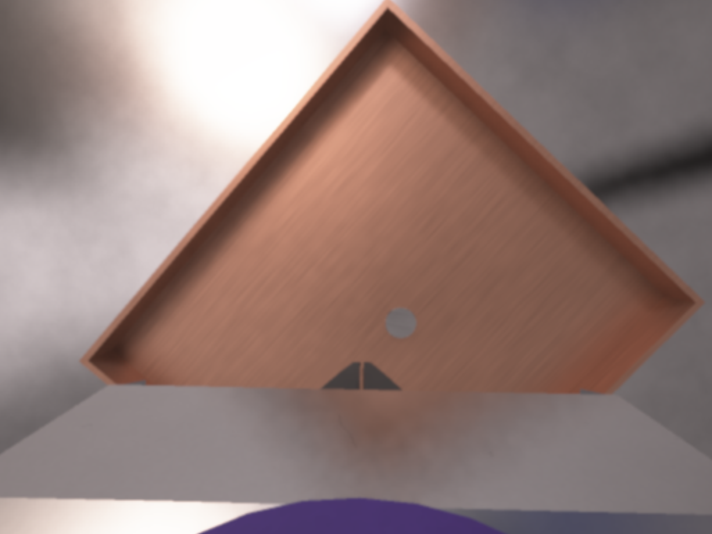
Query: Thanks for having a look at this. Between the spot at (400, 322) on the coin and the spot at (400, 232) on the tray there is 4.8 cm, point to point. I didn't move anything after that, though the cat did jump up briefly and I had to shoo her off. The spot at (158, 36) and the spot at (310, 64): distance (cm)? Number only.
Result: 7.8
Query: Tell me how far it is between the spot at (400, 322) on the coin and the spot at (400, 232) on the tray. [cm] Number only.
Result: 4.8
